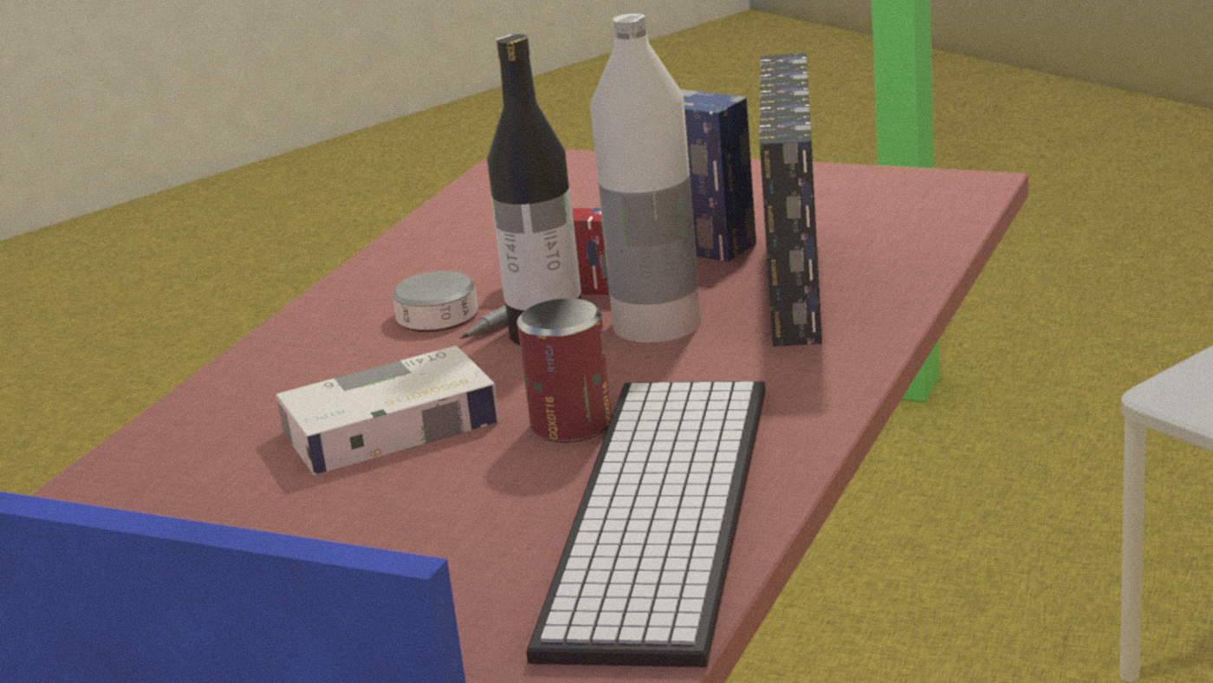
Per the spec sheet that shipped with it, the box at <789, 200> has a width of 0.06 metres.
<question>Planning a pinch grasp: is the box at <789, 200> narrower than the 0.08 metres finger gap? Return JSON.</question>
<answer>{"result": true}</answer>
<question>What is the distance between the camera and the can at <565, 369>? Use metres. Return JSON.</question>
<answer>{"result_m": 2.15}</answer>
